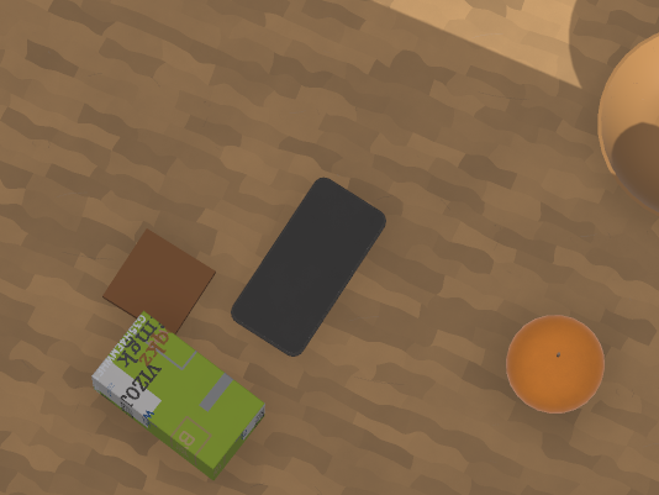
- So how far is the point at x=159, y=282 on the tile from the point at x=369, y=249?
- 0.18m.
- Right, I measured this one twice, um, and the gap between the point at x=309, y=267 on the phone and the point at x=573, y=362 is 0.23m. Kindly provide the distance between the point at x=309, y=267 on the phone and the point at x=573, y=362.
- 0.23m.
